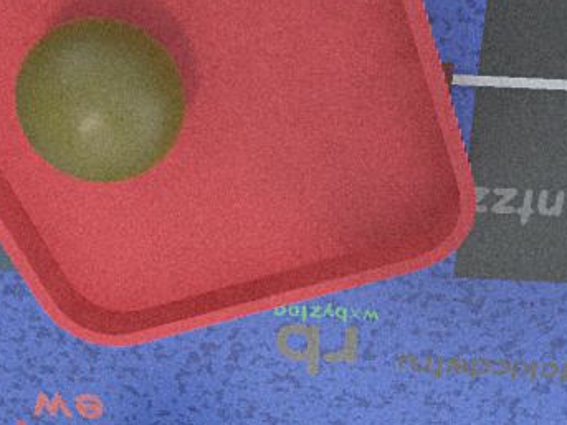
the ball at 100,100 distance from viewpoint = 181 mm
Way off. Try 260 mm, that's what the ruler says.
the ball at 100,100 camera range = 260 mm
